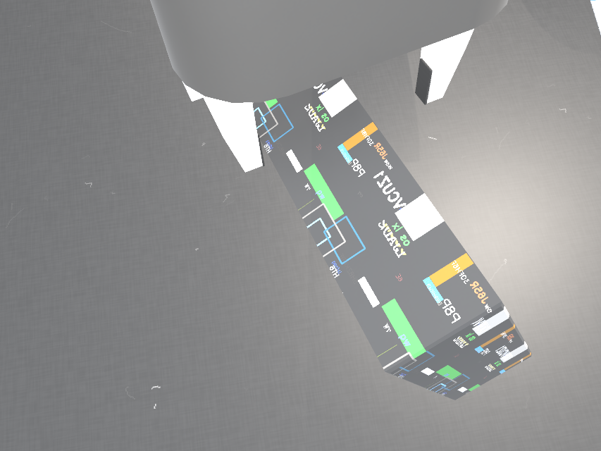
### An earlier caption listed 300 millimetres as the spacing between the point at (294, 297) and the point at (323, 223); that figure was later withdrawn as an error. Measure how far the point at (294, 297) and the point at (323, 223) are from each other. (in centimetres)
21.9 centimeters

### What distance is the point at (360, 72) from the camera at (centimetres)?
46.1 centimeters

